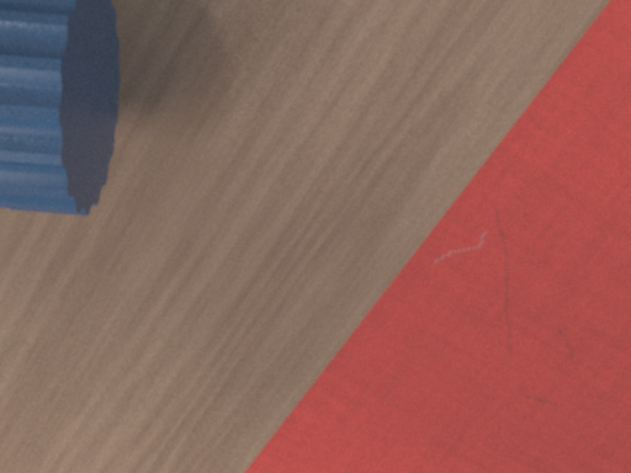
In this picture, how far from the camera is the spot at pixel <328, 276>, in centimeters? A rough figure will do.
16 cm.
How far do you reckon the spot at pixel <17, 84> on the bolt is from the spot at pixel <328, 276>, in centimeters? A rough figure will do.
7 cm.
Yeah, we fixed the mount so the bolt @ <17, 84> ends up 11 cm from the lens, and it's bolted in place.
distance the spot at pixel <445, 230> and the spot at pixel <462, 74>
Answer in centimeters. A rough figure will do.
3 cm.
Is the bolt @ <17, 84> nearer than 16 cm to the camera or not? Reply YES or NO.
YES.
